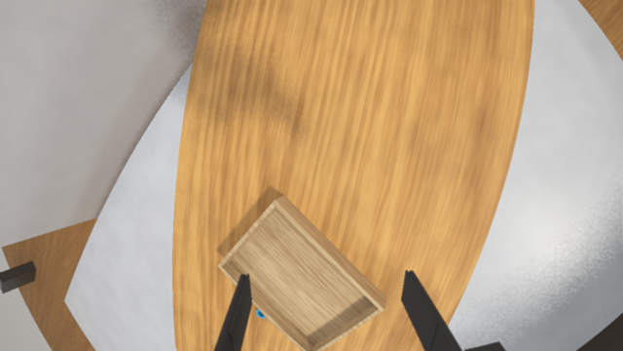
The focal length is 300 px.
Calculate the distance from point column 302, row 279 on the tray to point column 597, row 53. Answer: 41 centimetres
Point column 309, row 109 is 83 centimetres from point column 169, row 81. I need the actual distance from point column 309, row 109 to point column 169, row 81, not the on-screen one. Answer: 83 centimetres
